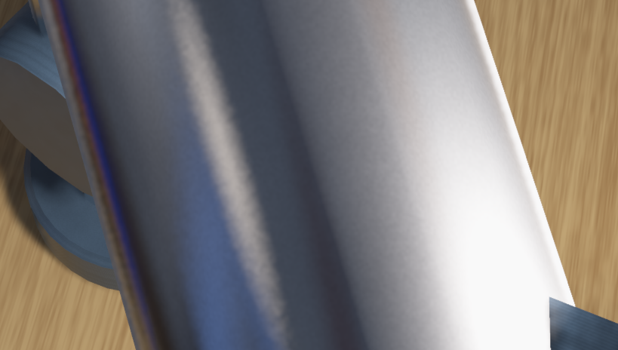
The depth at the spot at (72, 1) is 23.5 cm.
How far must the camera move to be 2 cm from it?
21.5 cm
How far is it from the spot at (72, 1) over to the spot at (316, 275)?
~6.1 cm
